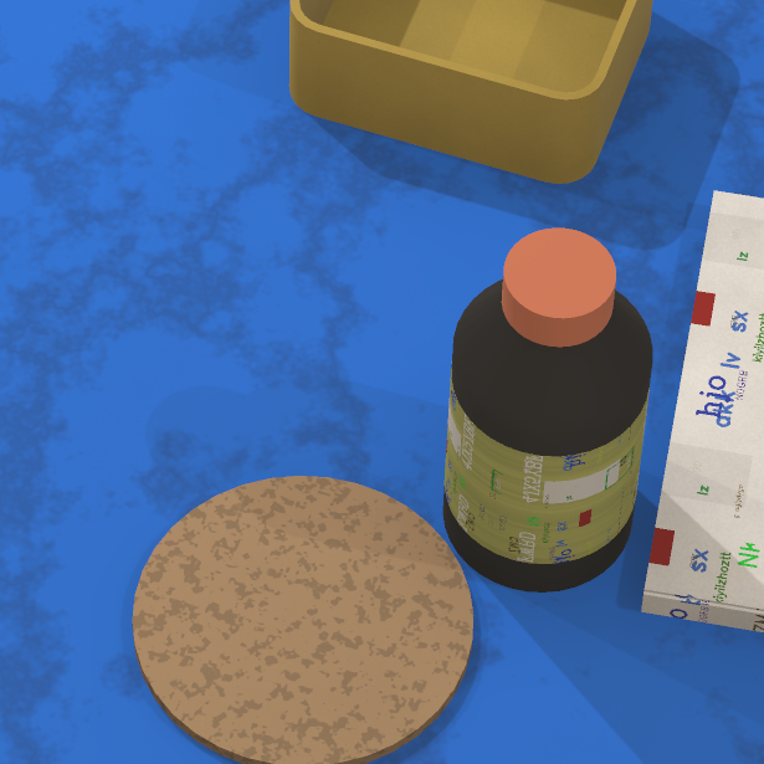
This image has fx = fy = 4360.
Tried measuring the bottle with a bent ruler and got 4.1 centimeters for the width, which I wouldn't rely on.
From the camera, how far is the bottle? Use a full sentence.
The camera is separated from the bottle by 117 centimeters.
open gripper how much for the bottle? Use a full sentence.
The span of the bottle from edge to edge is 5.3 centimeters.
